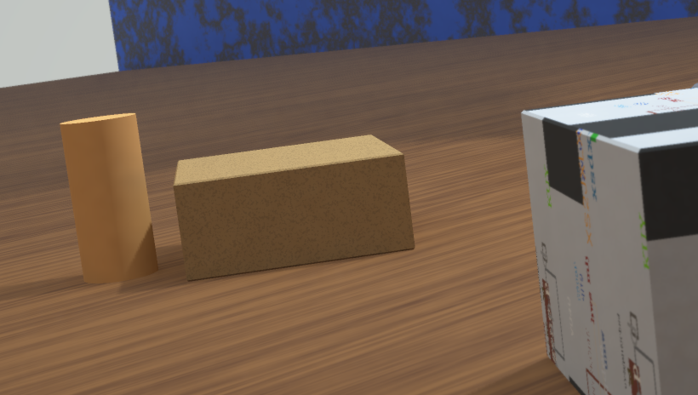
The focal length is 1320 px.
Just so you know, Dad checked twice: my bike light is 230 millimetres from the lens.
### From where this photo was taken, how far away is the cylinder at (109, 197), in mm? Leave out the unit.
629

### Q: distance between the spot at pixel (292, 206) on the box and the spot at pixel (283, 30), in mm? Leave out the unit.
4147

